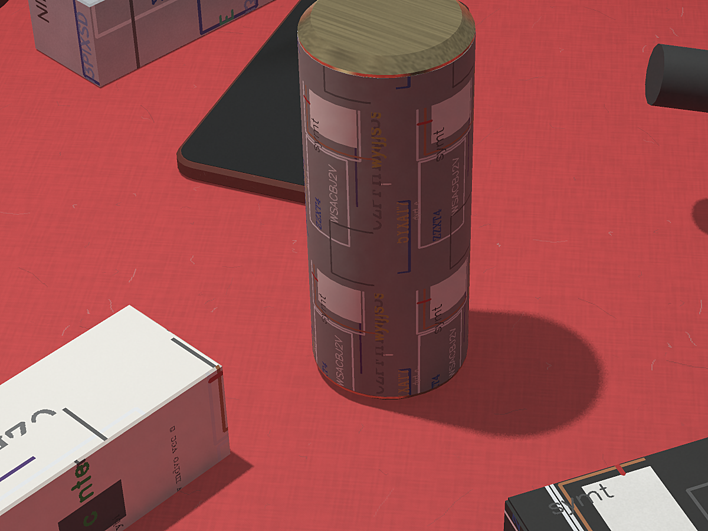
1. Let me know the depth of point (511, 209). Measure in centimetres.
about 66.8 cm
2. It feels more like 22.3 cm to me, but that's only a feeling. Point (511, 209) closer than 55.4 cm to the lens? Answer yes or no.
no
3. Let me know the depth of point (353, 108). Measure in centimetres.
about 51.2 cm
